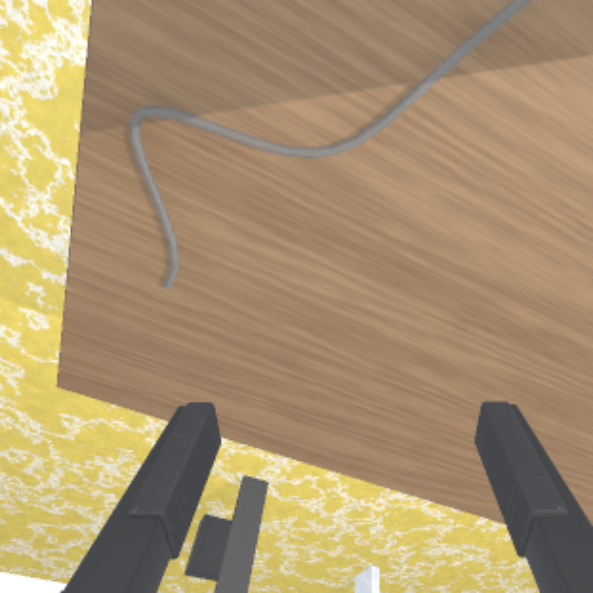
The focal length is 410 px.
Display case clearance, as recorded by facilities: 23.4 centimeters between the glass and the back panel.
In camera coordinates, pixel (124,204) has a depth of 33.1 centimeters.
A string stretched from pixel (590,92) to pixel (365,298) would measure 20.4 centimeters.
